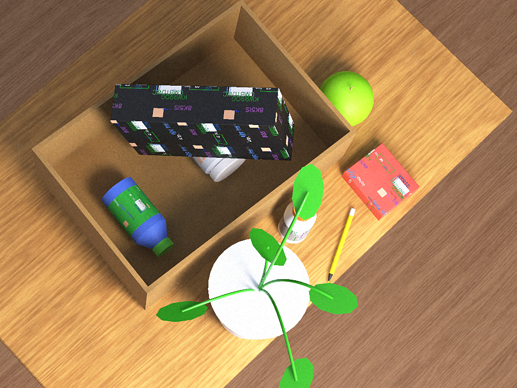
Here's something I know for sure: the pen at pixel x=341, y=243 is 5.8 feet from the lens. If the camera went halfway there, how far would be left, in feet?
2.9 feet.

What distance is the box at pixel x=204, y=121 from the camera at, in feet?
~5.2 feet.

